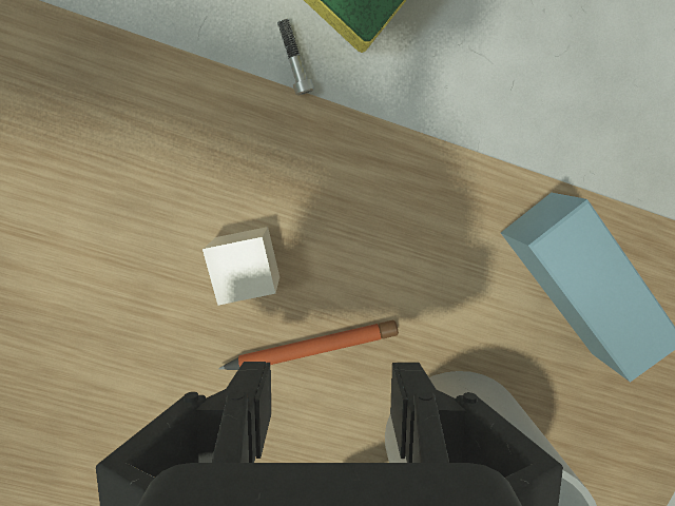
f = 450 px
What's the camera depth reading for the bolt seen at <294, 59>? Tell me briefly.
About 206 mm from the camera.
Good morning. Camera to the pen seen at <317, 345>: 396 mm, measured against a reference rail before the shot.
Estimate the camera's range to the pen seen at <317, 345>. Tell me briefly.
396 mm, going by the figure you gave.
